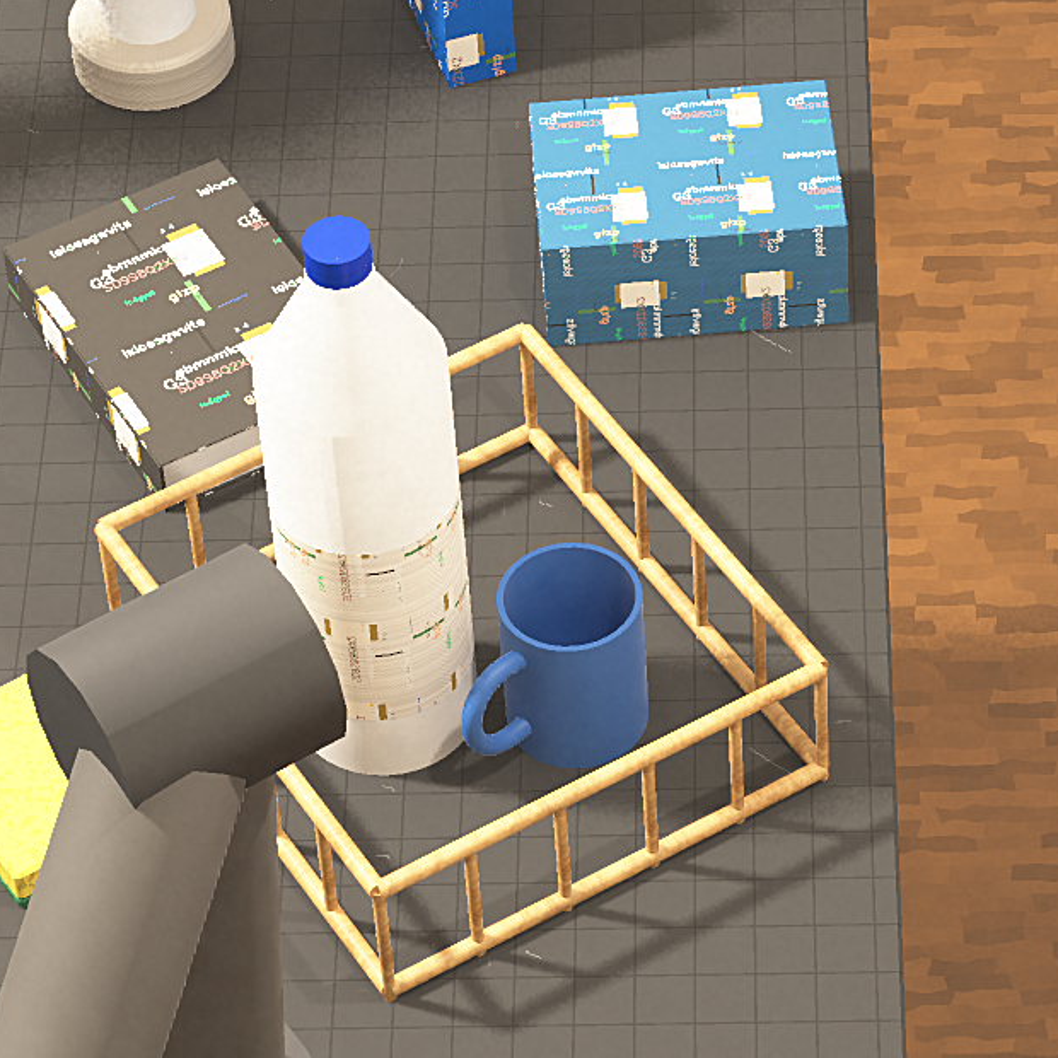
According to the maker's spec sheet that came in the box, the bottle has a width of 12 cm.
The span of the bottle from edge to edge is 12 cm.
